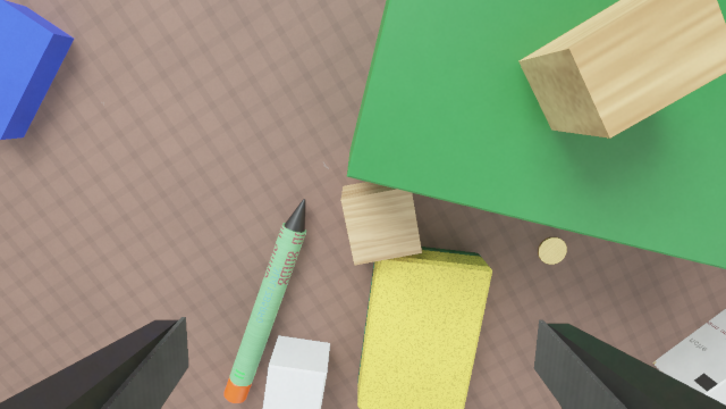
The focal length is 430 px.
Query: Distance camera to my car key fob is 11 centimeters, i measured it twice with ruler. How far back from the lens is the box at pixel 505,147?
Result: approximately 16 centimeters
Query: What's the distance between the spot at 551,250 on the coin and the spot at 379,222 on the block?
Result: approximately 12 centimeters
